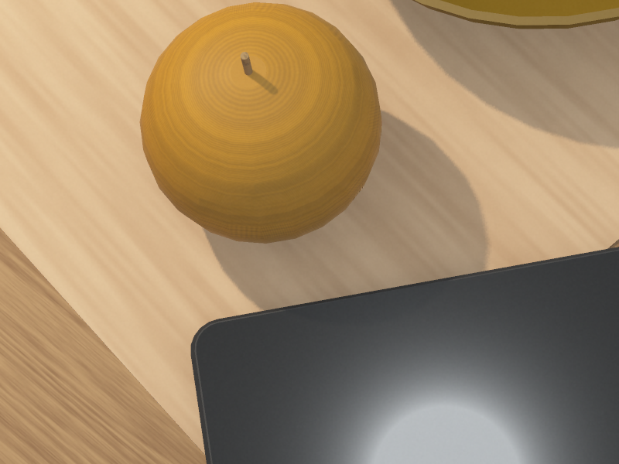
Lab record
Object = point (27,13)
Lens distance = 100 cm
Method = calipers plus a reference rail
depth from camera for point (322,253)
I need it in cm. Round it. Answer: 94 cm
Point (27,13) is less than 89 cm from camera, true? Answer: No
